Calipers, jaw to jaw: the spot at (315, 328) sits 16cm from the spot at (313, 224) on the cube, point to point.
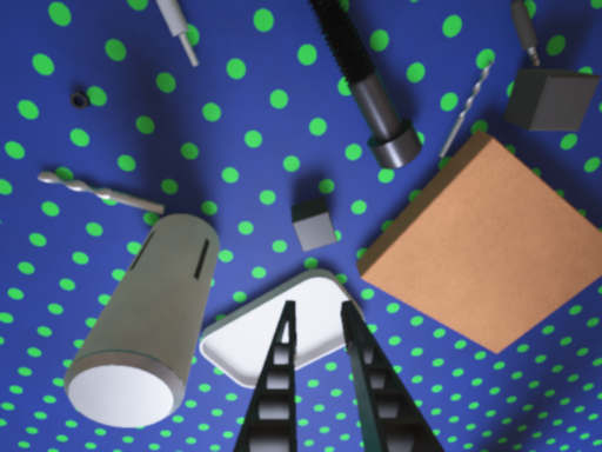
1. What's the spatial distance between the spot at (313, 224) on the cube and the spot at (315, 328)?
16cm
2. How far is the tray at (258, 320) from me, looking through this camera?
approximately 39.5cm
